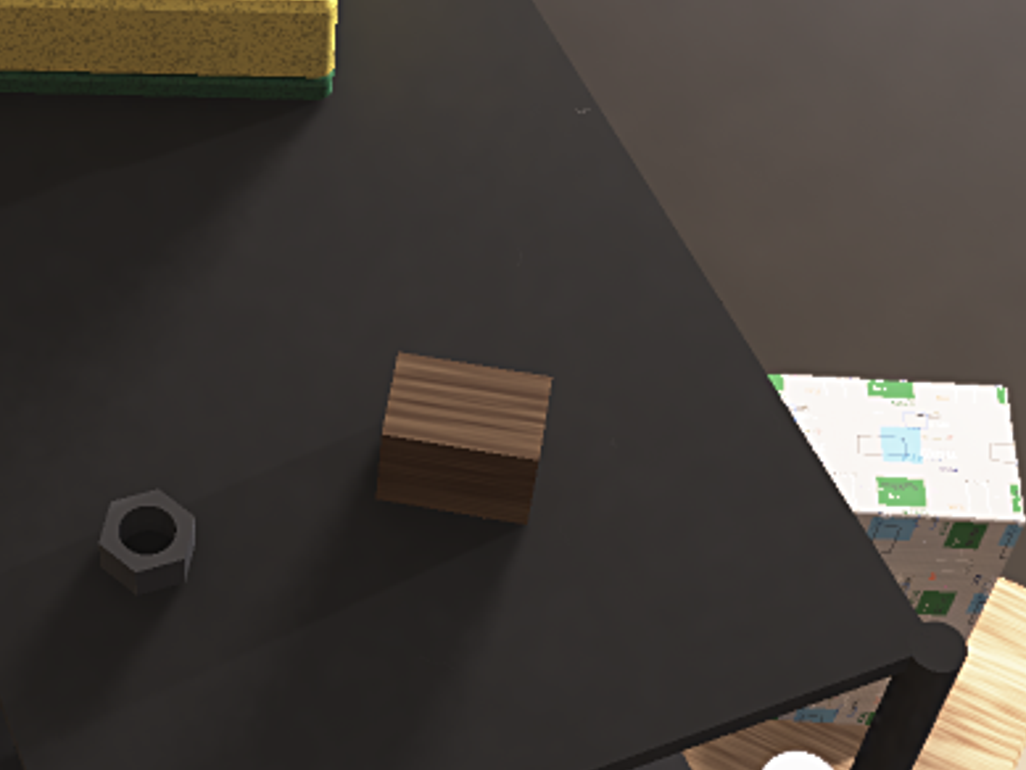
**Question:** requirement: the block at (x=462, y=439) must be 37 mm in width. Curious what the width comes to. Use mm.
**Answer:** about 29 mm

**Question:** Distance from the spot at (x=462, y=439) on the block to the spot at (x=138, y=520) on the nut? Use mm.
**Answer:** about 62 mm

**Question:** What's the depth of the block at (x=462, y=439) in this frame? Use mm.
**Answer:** about 450 mm

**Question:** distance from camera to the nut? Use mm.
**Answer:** about 461 mm

